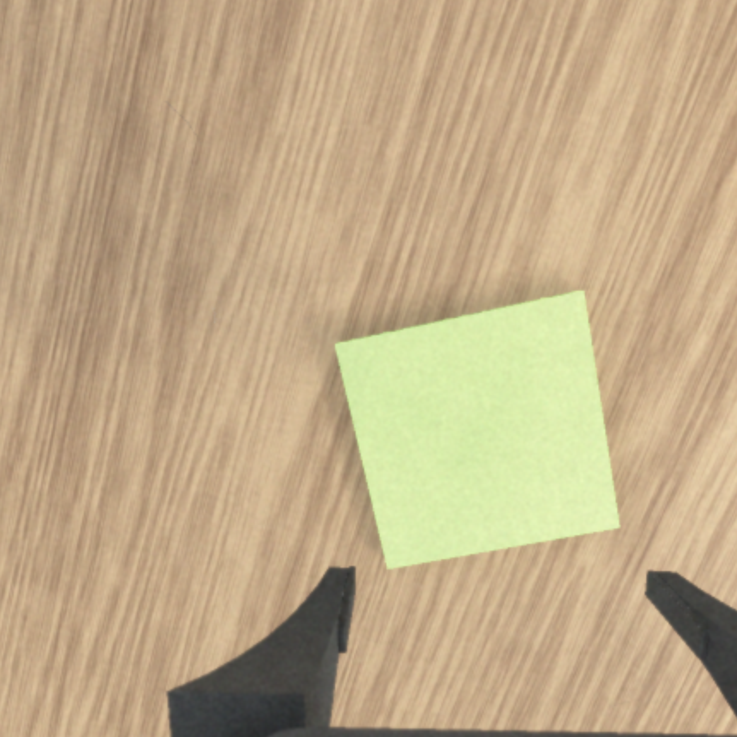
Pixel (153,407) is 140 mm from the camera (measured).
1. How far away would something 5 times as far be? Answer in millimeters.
700 mm.
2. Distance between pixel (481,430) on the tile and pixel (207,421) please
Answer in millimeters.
About 69 mm.
